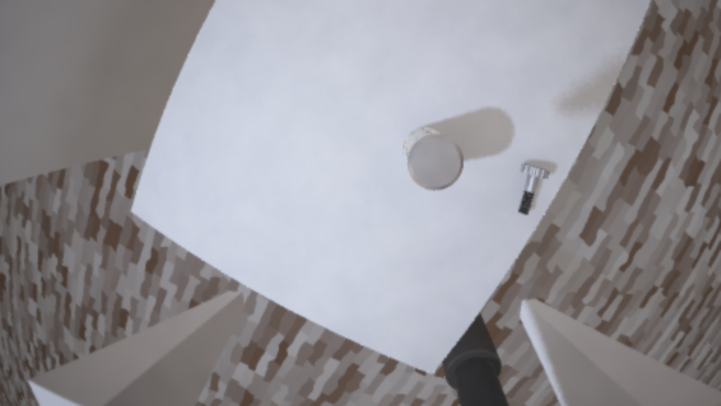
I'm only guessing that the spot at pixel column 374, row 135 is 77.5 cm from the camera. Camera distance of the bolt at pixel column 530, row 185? ~44 cm.
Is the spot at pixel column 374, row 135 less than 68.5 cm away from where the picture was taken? Yes.
